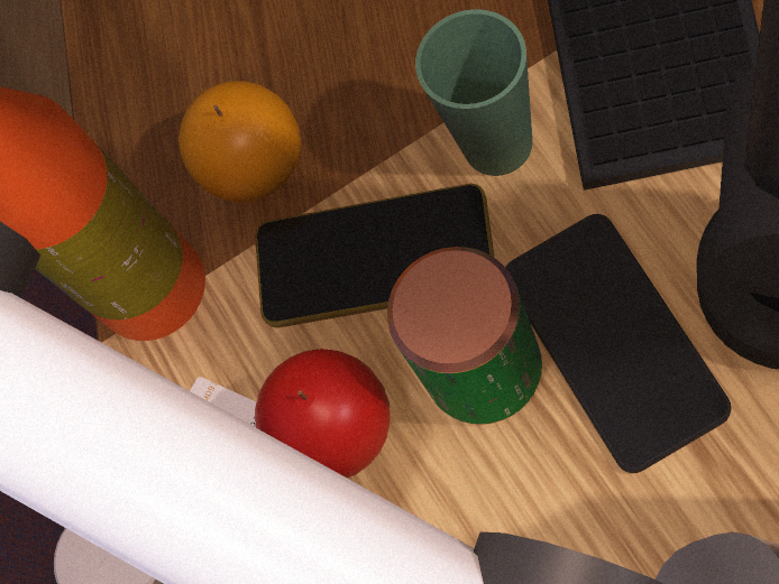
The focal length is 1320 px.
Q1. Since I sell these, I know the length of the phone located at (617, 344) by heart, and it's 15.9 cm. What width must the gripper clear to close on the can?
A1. 7 cm

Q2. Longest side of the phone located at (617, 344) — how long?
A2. 15.9 cm

